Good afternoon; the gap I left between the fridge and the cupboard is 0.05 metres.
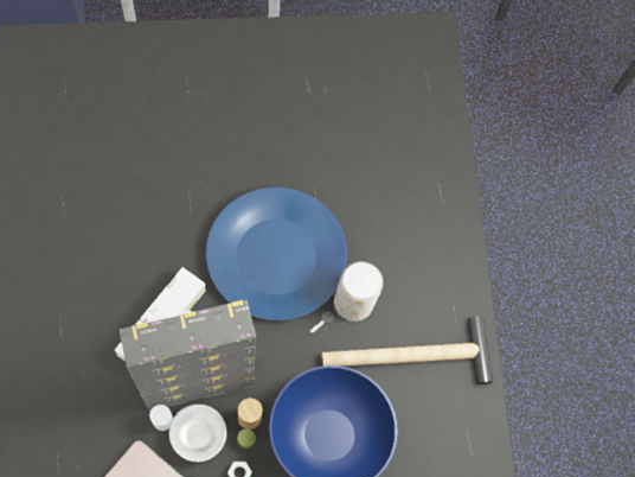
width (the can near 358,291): 0.06 metres
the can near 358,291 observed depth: 1.45 metres
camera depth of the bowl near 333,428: 1.5 metres
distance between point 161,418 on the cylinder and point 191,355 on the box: 0.26 metres
